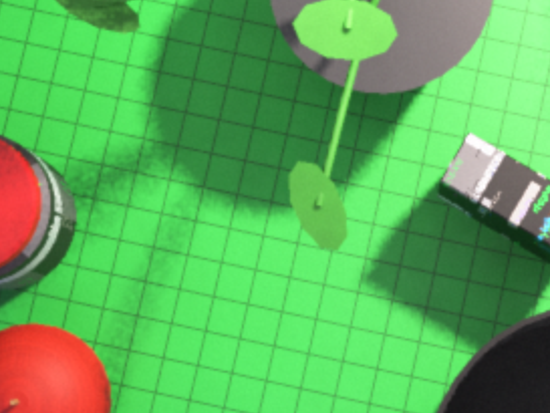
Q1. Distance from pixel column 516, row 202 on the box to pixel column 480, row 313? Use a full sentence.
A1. Going straight from pixel column 516, row 202 on the box to pixel column 480, row 313 covers 3.9 inches.

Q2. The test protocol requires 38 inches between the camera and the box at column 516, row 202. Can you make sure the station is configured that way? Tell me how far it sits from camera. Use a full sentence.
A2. The distance between the lens and the box at column 516, row 202 is 36.2 inches.

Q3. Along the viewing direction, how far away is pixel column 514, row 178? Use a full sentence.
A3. Measured from the camera, pixel column 514, row 178 is 36.2 inches away.

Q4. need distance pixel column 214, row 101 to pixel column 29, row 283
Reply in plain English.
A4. Straight-line distance, pixel column 214, row 101 to pixel column 29, row 283: 5.6 inches.

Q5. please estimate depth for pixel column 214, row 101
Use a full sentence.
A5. Pixel column 214, row 101 has a depth from the camera of 40.1 inches.

